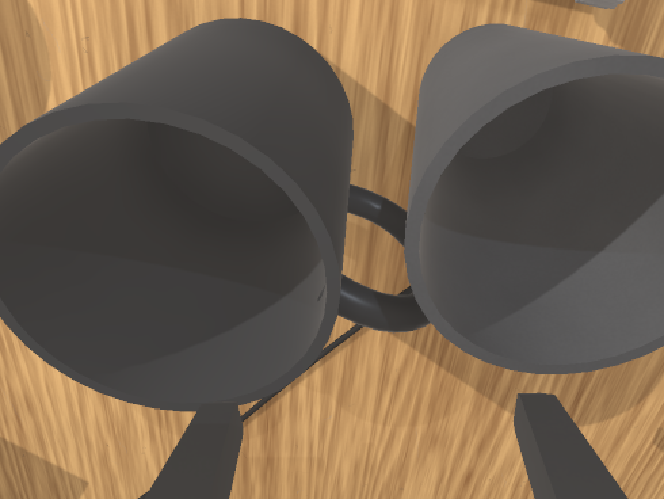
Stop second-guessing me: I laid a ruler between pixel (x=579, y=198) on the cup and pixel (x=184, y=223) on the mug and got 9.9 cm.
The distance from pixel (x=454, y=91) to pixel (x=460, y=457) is 17 cm.
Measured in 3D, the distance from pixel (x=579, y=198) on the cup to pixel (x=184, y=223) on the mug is 9.9 cm.
